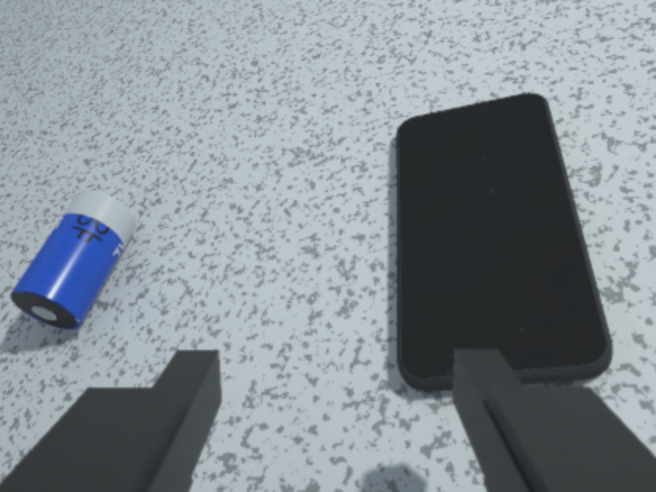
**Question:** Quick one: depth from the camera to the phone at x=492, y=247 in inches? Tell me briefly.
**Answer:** 8.7 inches from the camera.

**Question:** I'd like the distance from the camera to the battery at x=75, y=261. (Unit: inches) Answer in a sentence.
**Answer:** It's 10.5 inches away.

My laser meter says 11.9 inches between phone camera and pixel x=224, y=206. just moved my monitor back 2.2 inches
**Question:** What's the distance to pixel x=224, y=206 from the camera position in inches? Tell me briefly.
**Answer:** Depth: 11.9 inches.

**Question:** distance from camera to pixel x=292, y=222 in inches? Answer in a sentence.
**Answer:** That's 11 inches.

